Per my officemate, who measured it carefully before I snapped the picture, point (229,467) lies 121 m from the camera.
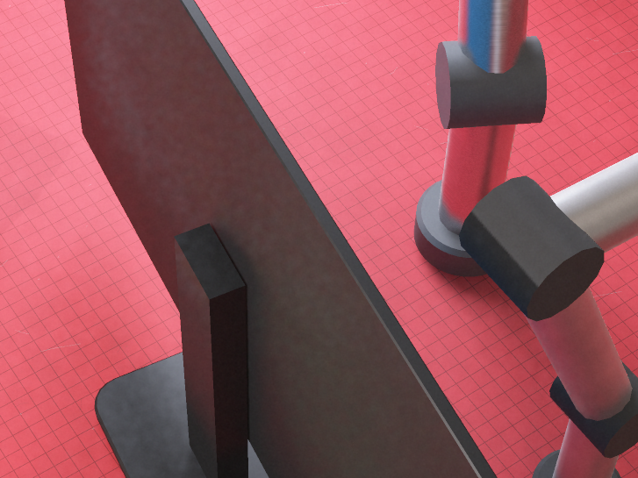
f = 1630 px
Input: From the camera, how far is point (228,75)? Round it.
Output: 91 centimeters.
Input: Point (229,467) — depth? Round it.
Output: About 121 centimeters, going by the photo. Is 121 m a typo?
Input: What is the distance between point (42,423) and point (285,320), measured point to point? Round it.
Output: 38 centimeters.
